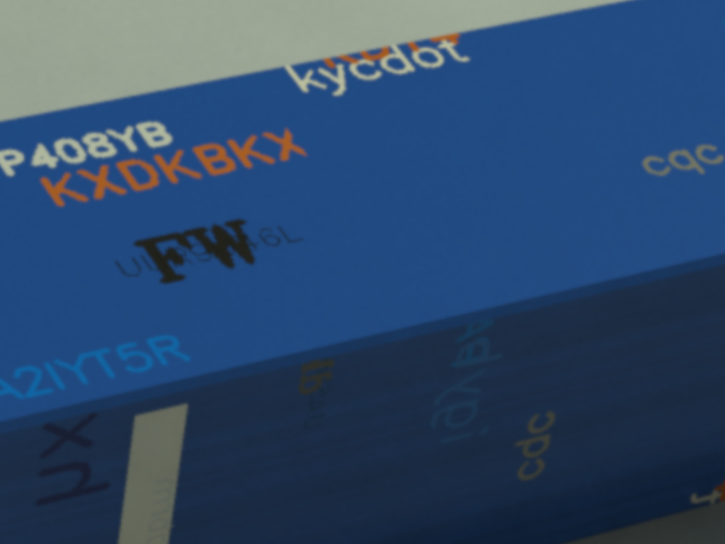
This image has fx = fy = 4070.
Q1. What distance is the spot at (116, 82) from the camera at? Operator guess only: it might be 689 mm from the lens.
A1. 493 mm from the camera.

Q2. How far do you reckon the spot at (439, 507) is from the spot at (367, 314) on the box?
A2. That's roughly 28 mm.

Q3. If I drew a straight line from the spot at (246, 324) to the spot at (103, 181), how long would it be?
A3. Around 25 mm.

